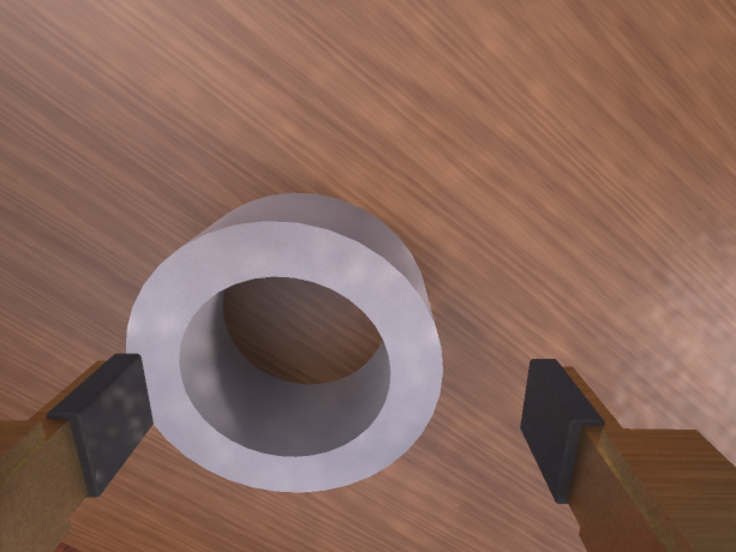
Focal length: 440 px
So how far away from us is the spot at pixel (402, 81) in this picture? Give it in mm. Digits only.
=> 166
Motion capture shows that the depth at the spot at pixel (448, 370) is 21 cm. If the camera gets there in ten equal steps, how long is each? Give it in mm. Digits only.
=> 21
